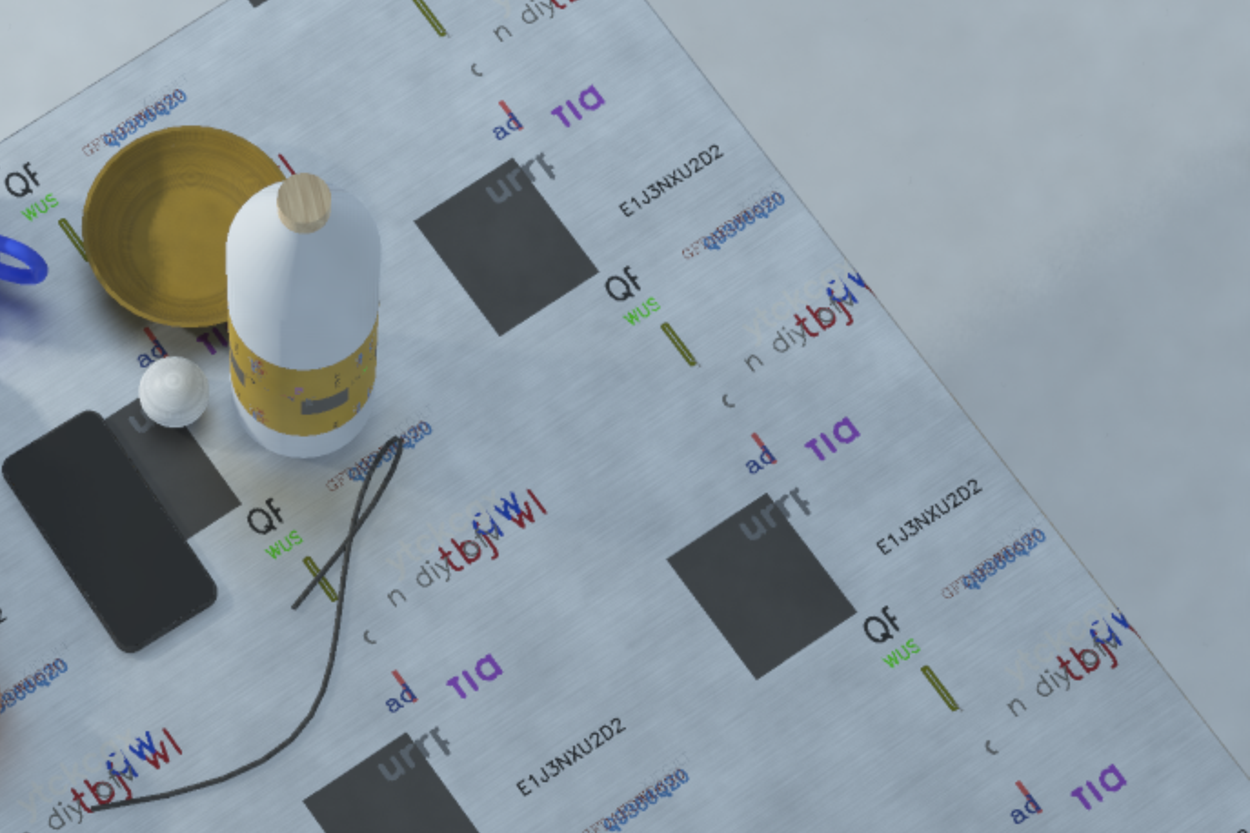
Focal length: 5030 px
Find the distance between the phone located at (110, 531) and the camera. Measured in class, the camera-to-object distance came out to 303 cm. 303 cm
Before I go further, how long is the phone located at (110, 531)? around 14 cm
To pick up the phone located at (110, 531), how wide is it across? around 7 cm
